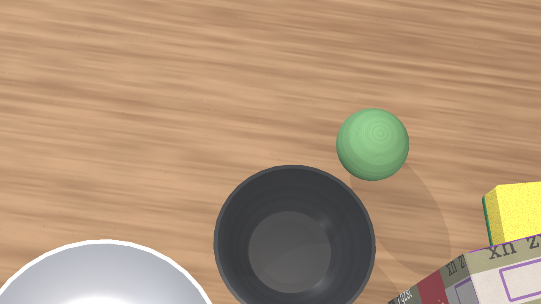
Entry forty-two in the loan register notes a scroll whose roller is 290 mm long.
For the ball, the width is 55 mm.
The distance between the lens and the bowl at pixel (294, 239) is 721 mm.
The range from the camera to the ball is 697 mm.
